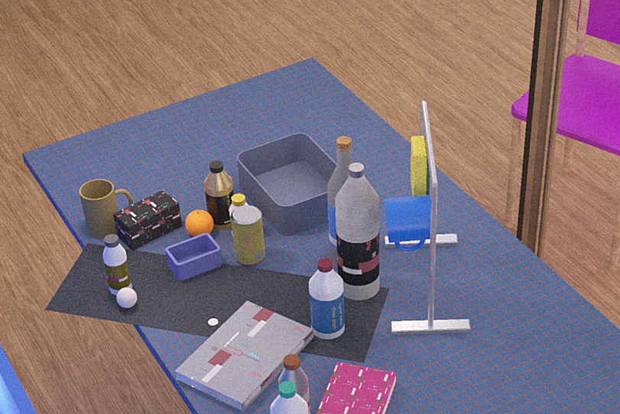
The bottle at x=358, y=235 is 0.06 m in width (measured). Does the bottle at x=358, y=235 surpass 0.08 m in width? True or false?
false

